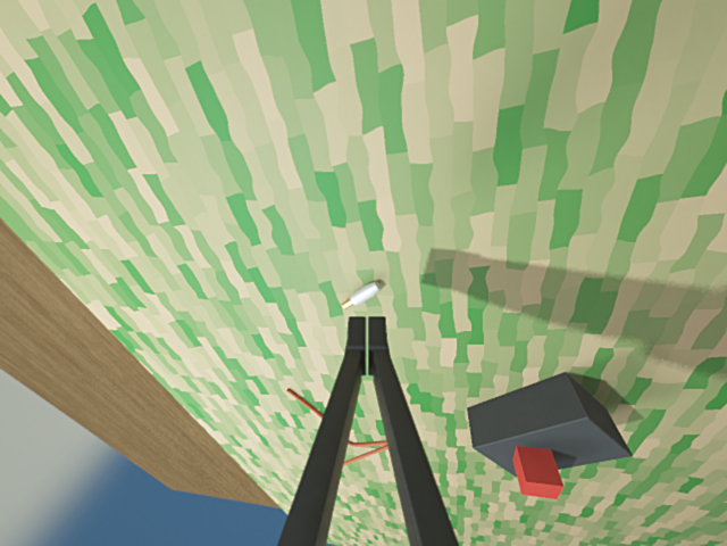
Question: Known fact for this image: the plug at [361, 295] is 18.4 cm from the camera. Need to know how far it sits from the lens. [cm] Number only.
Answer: 18.4

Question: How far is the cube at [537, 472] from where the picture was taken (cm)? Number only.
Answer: 19.2

